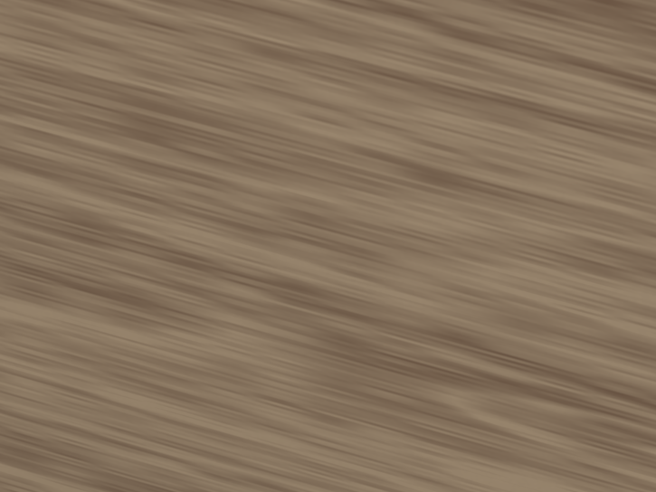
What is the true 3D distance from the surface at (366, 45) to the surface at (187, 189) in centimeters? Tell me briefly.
Looks like 3.8 centimetres.

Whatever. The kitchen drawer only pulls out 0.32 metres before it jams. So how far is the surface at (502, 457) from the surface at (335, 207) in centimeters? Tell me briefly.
It's about 4.9 centimetres.

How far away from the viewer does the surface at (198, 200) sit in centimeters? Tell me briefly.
The surface at (198, 200) sits about 30.3 centimetres away.

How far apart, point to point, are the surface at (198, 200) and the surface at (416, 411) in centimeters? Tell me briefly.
About 4.6 centimetres.

